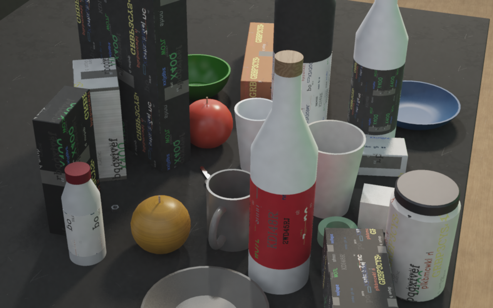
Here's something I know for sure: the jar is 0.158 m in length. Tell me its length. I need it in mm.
158

